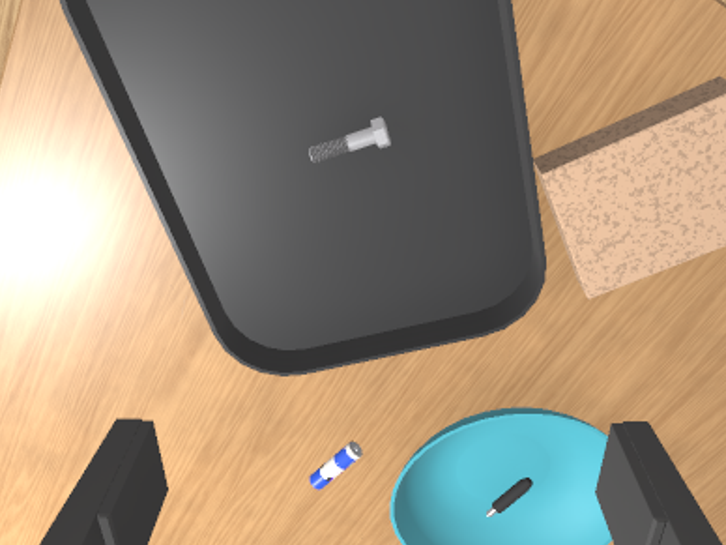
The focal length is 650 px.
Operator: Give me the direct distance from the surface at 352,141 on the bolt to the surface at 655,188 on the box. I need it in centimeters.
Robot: 18.1 cm
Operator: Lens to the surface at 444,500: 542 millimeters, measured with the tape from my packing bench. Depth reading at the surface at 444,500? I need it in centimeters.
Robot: 54.2 cm, as you mentioned.
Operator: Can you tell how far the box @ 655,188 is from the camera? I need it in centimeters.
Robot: It's 38.3 cm away.
